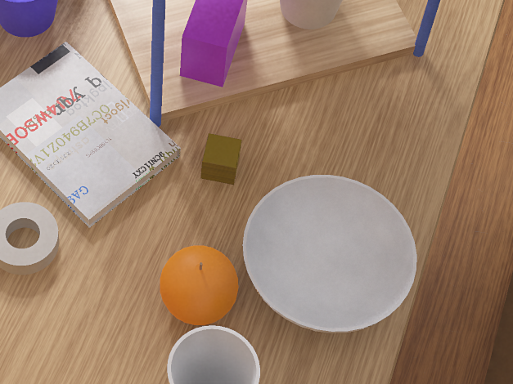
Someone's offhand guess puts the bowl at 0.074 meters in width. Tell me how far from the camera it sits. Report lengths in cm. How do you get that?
True size ≈ 15.6 cm
Endpoints: (243, 254), (416, 254)
Apparent size = 416 - 243 = 173 px
Focal length ≈ 1290 px
Distance = focal length · true size / apparent size = 1290 · 15.6 / 173 = 116.3 cm
